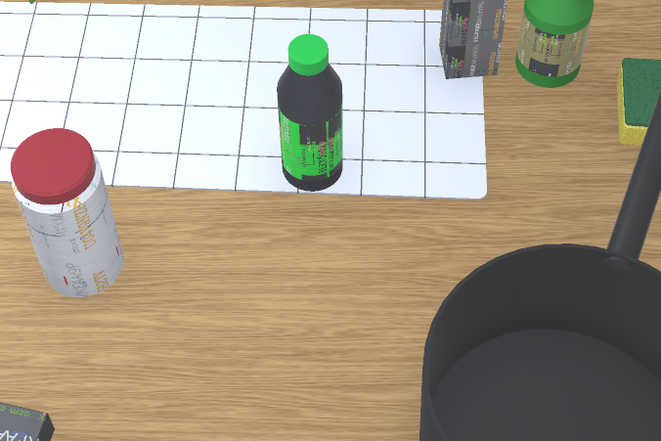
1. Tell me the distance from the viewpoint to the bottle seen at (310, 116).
~38.1 inches
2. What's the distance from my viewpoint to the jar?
~35.6 inches
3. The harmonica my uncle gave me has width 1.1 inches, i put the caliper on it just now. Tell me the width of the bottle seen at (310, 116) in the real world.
~1.9 inches
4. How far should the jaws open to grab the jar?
~2.5 inches
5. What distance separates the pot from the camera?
~36.6 inches
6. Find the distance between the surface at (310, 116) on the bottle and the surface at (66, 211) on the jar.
~7.9 inches
